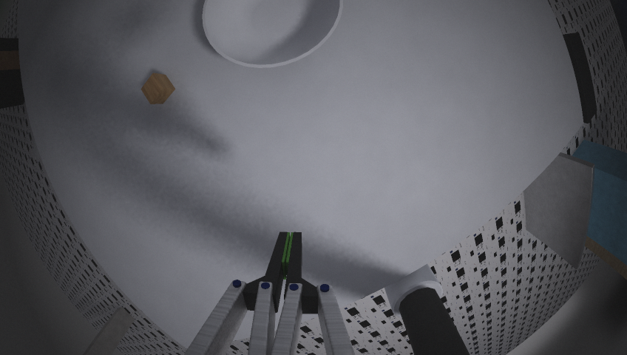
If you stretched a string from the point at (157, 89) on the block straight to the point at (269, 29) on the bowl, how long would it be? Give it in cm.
approx. 14.2 centimetres

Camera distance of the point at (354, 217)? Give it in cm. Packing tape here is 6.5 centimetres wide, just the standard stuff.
approx. 27.3 centimetres

